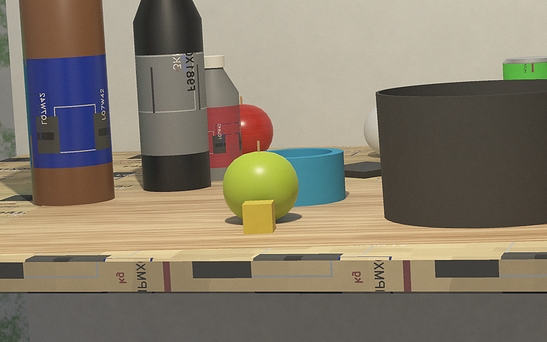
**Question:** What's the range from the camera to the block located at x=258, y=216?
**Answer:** about 1.43 m

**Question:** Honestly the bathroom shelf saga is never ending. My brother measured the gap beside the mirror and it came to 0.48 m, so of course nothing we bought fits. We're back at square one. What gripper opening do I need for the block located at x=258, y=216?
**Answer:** about 0.03 m

